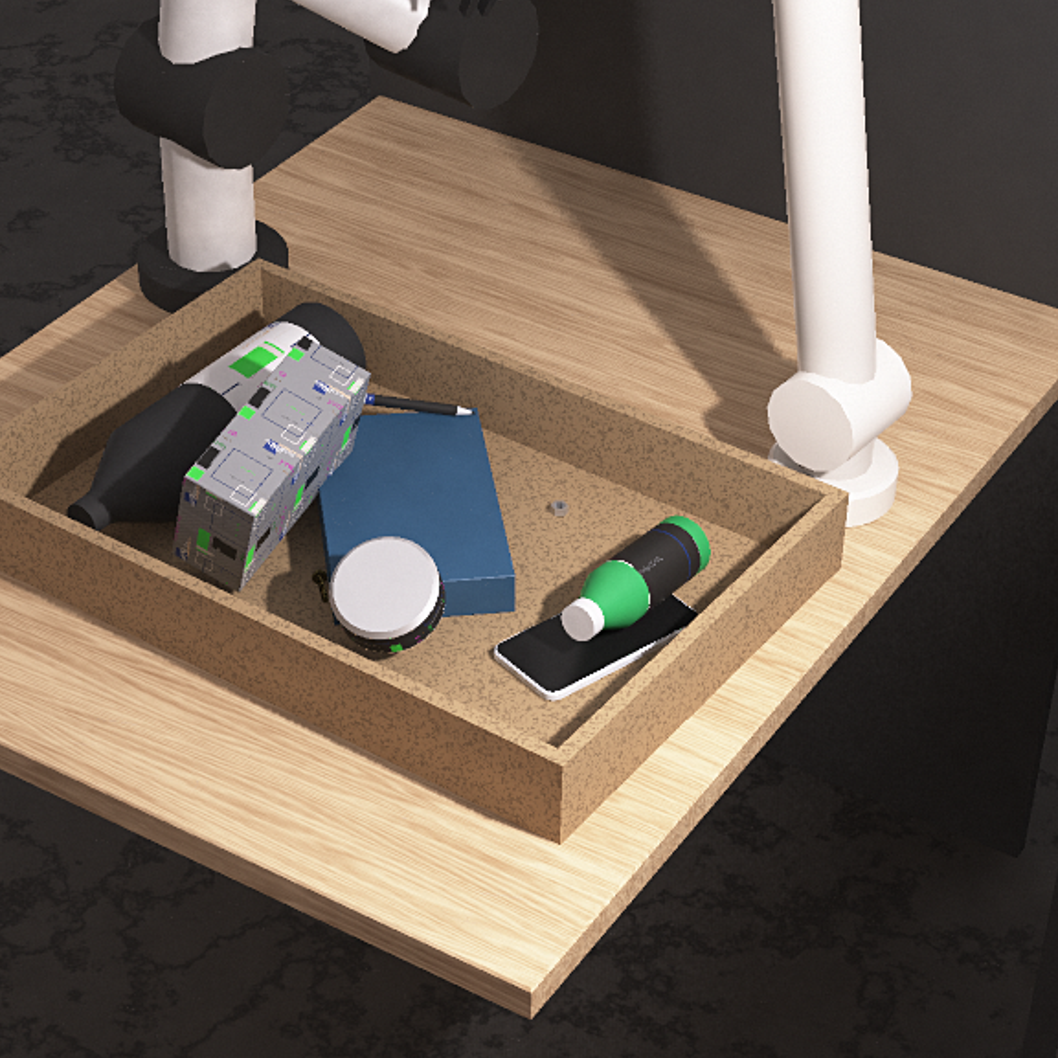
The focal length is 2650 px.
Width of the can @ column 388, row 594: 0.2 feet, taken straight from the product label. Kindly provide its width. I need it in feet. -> 0.2 feet
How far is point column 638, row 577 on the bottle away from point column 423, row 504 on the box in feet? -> 0.5 feet
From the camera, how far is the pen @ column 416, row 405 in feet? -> 5.4 feet
